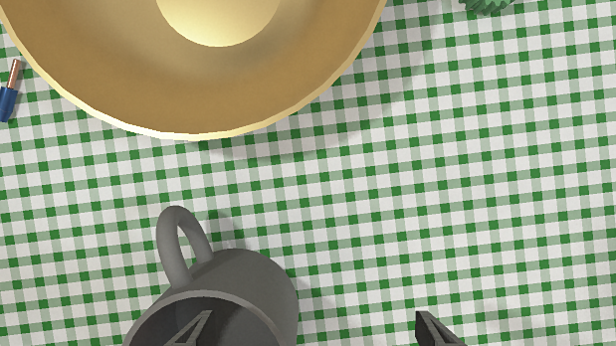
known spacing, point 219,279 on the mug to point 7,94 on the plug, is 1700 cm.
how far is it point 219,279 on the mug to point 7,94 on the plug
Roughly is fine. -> 1700 cm can't be right. It looks like about 17 cm.
